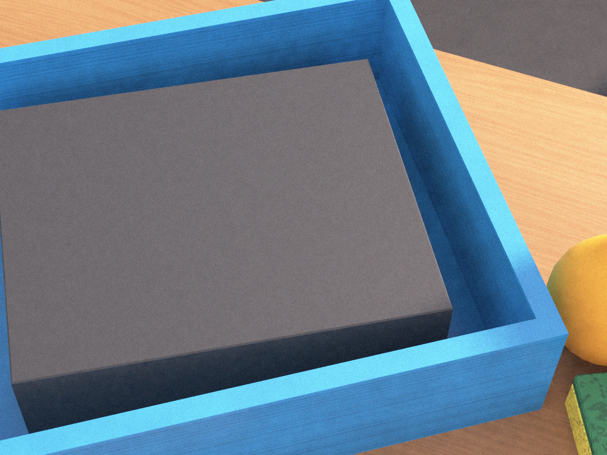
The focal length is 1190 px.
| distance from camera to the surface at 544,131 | 745 mm. |
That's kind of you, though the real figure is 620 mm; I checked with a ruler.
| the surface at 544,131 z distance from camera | 620 mm. |
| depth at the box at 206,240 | 512 mm. |
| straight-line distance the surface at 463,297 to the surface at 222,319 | 127 mm. |
